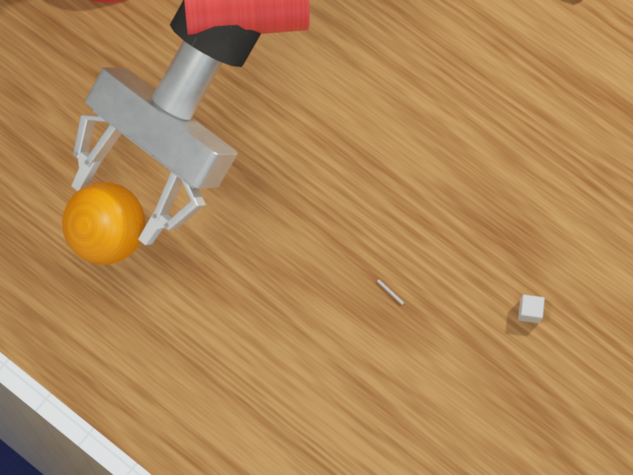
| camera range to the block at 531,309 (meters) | 1.69 |
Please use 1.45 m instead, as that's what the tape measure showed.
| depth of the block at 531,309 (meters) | 1.45 |
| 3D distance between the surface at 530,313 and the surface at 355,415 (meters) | 0.19 |
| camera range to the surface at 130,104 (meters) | 1.25 |
